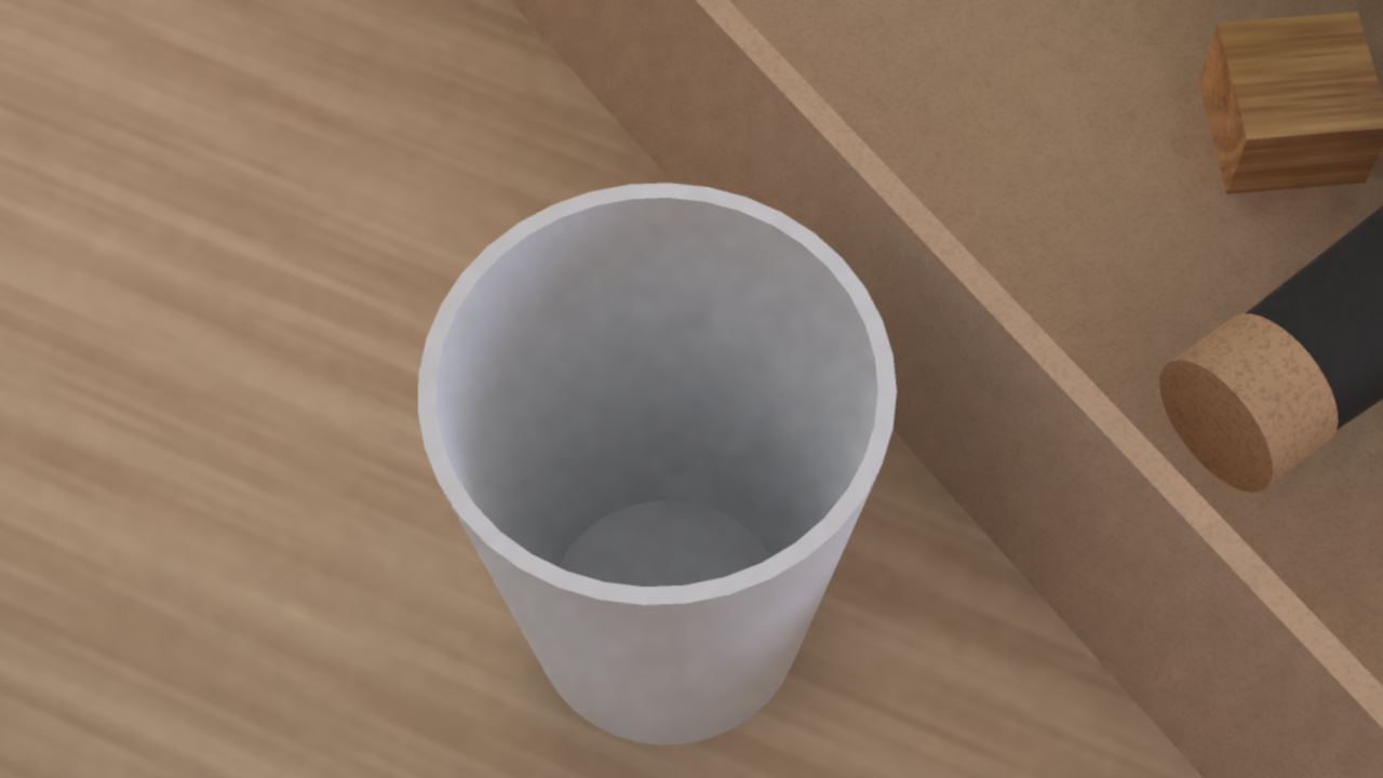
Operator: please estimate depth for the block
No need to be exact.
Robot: Somewhere near 47 cm.
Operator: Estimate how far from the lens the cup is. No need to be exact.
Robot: About 43 cm from the camera.
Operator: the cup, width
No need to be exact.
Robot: Something like 8 cm.
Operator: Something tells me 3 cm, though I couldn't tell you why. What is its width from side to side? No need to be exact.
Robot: 8 cm or so.
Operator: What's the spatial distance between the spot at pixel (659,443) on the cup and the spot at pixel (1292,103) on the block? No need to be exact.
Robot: Estimated: 16 cm.
